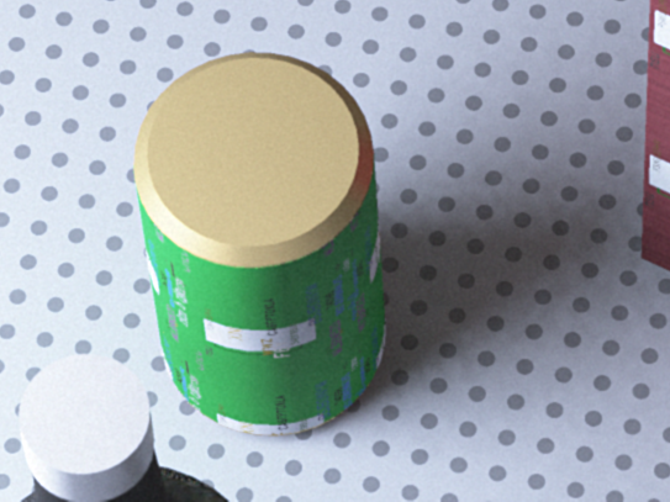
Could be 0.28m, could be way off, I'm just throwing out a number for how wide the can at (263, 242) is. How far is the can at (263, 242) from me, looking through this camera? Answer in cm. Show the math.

Physical span ≈ 6.4 cm
Endpoints: (149, 260), (378, 227)
Apparent span = sqrt((378 - 149)^2 + (260 - 227)^2) = 231 px
Focal length ≈ 5250 px
Depth = focal length * physical span / apparent span = 5250 * 6.4 / 231 = 145.5 cm
